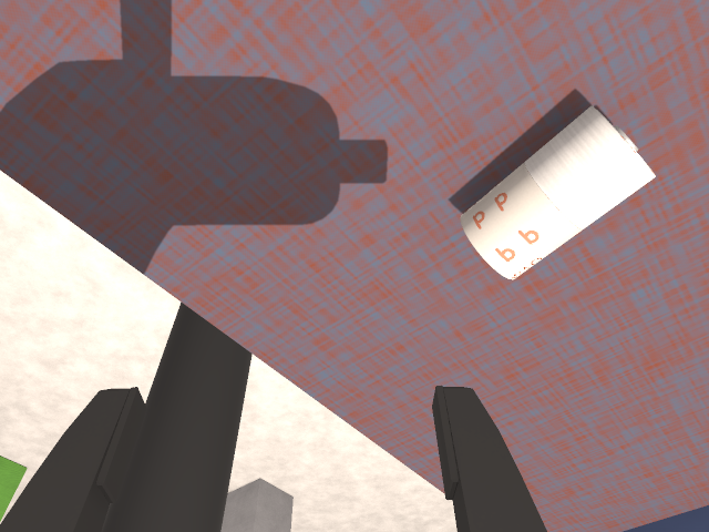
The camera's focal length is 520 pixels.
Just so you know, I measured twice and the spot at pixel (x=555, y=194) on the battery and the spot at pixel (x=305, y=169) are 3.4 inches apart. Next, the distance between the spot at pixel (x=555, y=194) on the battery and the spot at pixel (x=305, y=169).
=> 3.4 inches
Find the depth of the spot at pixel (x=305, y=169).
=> 7.5 inches
